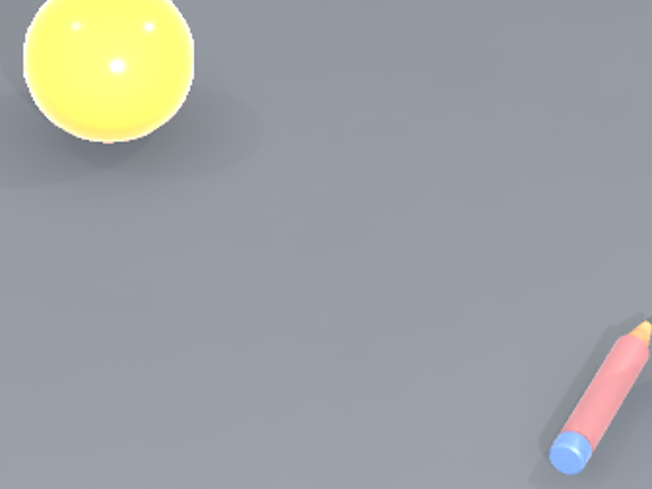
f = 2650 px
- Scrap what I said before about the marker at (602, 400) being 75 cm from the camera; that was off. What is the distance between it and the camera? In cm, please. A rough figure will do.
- About 103 cm.
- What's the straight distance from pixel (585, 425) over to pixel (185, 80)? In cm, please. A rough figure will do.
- About 27 cm.
